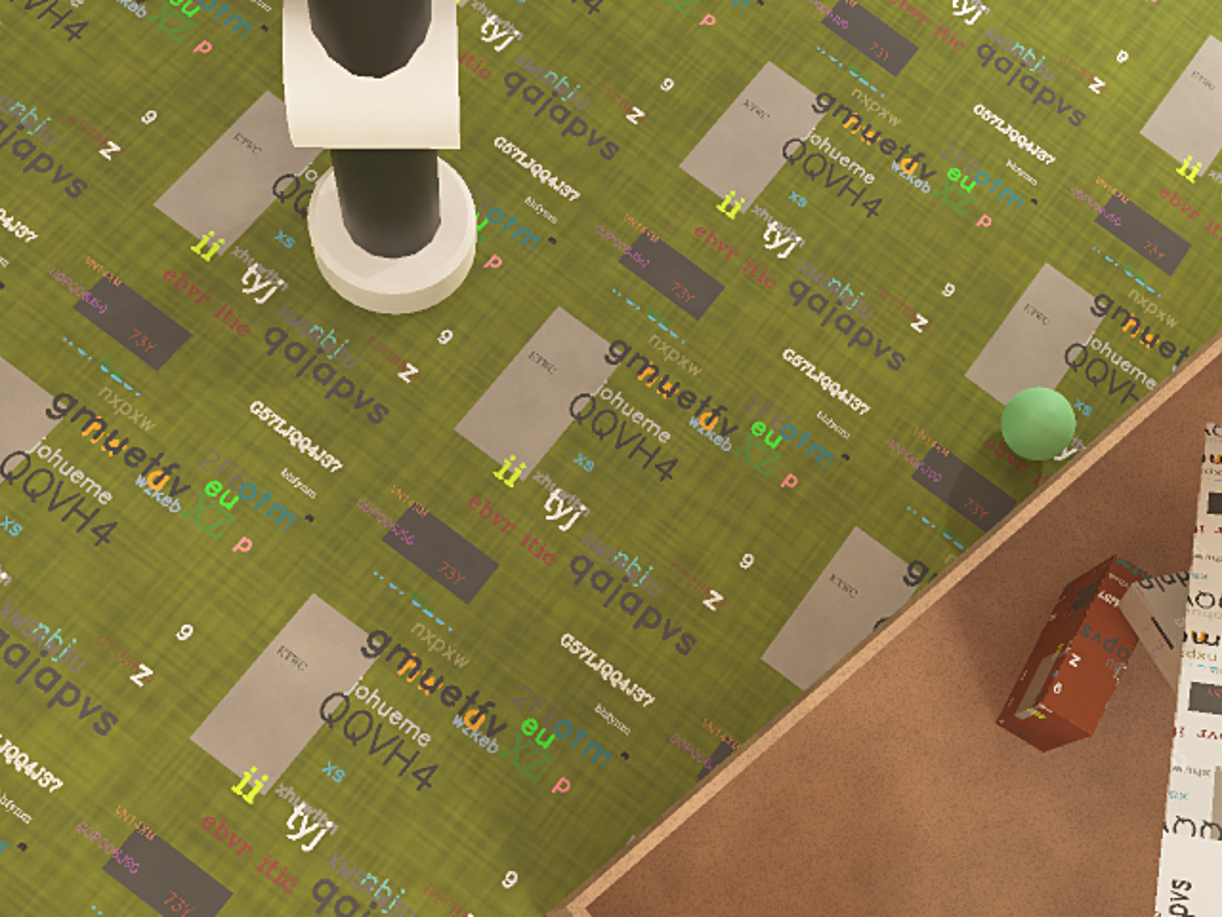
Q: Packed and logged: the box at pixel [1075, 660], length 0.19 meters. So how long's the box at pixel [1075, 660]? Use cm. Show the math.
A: True size = 19.0 cm (from the question)
There's nothing to calculate: the length is 19.0 cm.
